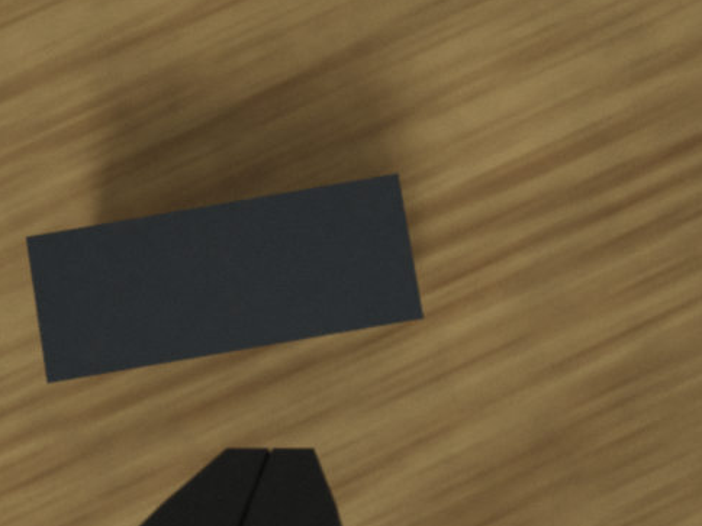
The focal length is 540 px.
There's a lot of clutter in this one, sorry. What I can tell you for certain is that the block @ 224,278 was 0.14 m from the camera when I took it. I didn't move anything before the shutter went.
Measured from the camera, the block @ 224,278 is 0.14 m away.
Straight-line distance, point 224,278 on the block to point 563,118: 0.12 m.
